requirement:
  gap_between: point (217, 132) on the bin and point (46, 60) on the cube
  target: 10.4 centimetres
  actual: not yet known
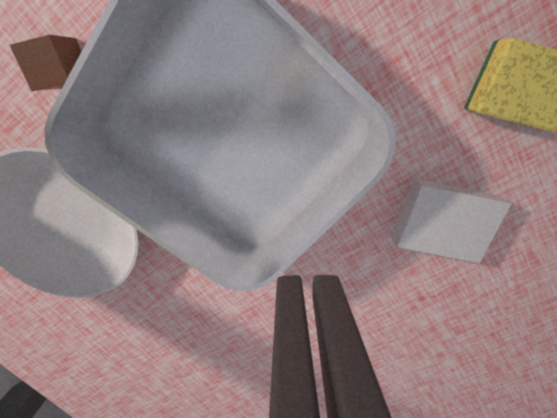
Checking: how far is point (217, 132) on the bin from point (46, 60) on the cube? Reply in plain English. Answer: About 14.1 centimetres, straight-line.
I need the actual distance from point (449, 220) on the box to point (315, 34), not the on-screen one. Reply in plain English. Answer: 20.8 centimetres
